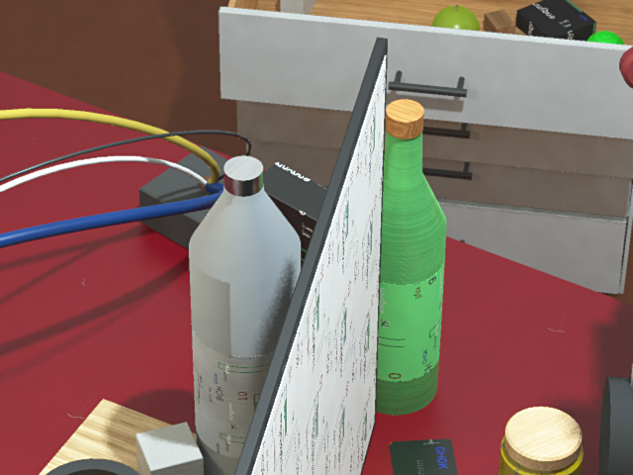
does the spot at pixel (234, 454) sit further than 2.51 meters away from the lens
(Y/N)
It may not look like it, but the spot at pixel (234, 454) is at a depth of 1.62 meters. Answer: N
